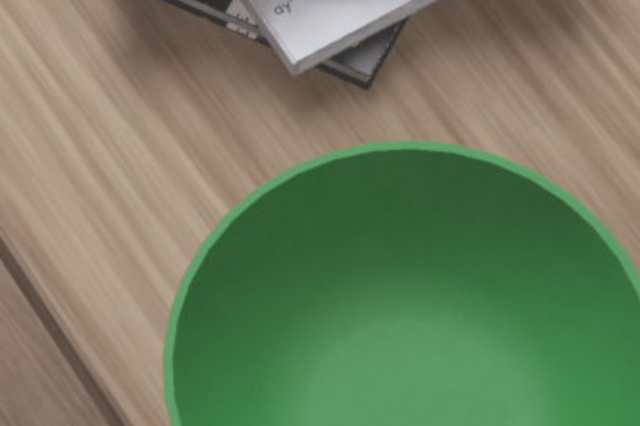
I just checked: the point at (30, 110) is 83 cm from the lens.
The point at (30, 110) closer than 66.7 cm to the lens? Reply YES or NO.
NO.

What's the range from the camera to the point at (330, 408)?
That's 78.3 cm.

